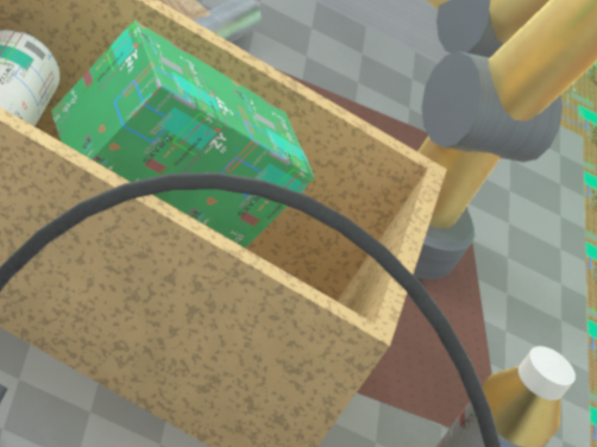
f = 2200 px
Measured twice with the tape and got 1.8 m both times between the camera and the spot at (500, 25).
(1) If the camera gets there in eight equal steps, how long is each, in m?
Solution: 0.225
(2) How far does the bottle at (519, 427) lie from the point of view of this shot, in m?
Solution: 1.482
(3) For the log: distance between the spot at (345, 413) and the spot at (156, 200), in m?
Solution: 0.26
